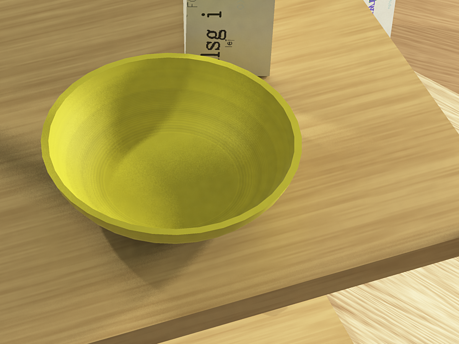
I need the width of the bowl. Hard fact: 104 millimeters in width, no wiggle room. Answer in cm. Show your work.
Physical size = 10.4 cm (from the question)
No estimate is needed, so the answer is 10.4 cm.
